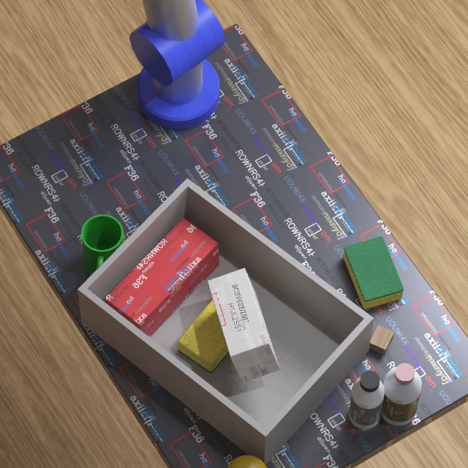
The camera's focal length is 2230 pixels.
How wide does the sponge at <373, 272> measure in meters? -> Roughly 0.07 m.
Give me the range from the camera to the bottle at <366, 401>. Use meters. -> Roughly 3.39 m.
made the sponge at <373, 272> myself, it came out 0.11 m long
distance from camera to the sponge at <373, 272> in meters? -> Roughly 3.62 m.
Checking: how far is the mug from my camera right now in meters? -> Roughly 3.66 m.
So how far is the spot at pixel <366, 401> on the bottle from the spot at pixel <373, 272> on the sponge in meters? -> Roughly 0.27 m.
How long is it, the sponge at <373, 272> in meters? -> 0.11 m.
